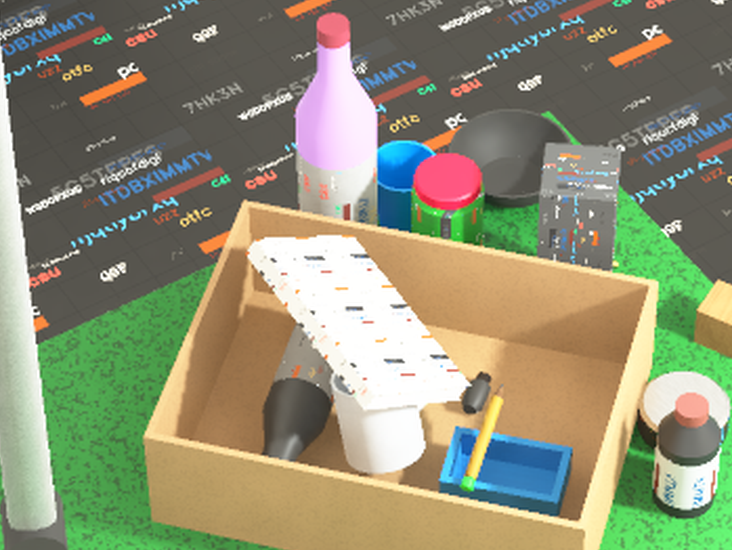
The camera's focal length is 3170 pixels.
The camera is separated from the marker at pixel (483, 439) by 2.88 m.
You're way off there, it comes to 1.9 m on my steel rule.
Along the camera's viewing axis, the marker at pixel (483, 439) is 1.9 m out.
